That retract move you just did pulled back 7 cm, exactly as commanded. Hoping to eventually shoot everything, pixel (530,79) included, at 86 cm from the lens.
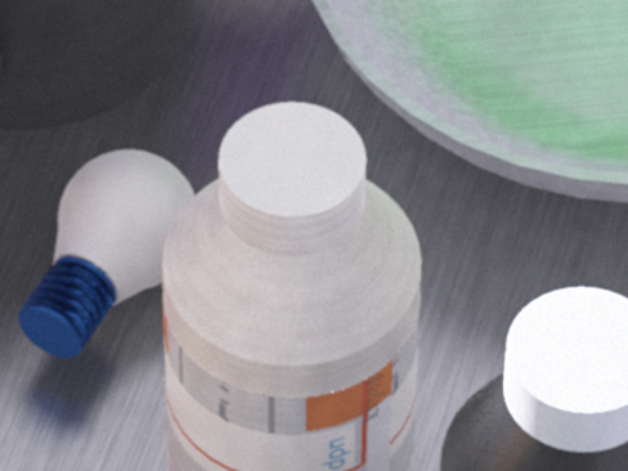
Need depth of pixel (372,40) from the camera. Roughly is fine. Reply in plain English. The depth is 109 cm.
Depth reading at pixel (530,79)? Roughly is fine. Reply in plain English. It's roughly 110 cm from the lens.
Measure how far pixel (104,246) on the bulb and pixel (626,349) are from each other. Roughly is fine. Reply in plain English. 18 cm
